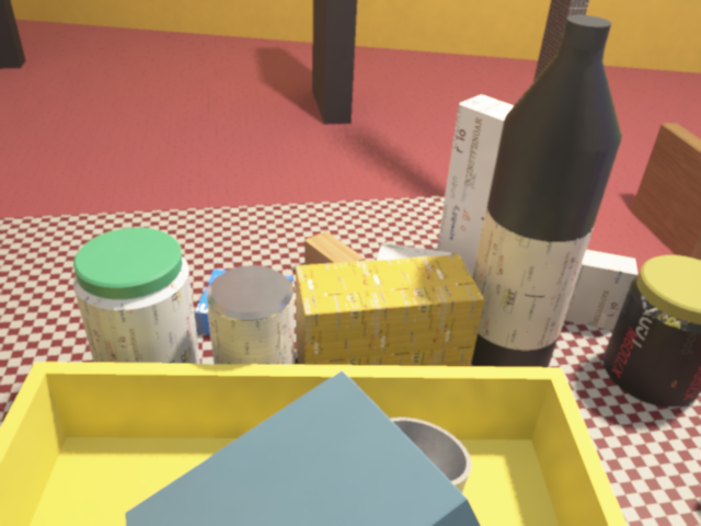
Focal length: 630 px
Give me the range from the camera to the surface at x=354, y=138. 2495 mm.
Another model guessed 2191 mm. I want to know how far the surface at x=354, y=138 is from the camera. 2495 mm.
